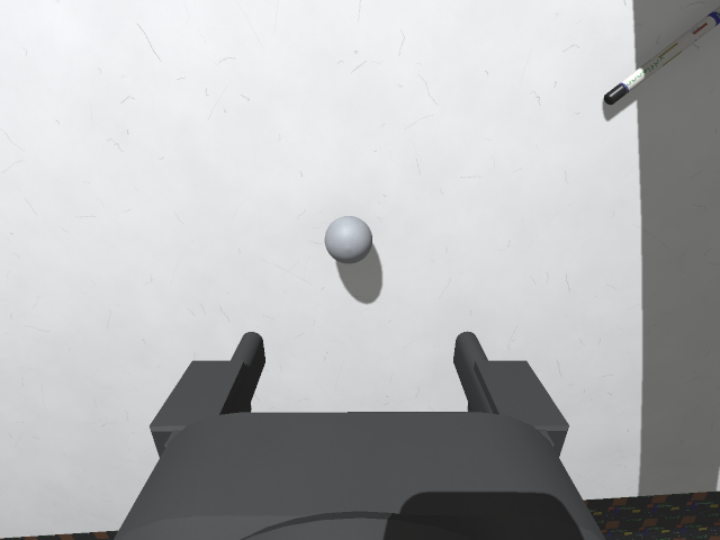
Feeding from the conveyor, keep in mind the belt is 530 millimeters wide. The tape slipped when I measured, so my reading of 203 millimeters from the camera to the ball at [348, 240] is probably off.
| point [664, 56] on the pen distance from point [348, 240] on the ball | 239 millimeters |
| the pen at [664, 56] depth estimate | 236 millimeters |
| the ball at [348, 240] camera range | 260 millimeters |
